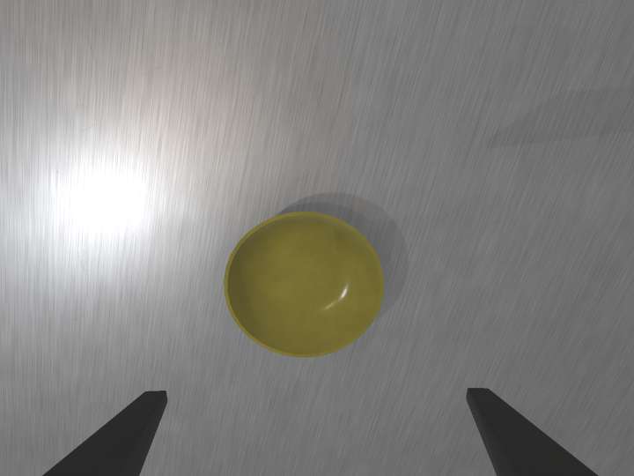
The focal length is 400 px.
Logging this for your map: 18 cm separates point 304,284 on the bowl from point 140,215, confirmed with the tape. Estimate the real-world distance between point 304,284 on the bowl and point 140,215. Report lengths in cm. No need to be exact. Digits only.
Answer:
18
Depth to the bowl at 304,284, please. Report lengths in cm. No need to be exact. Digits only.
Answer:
43
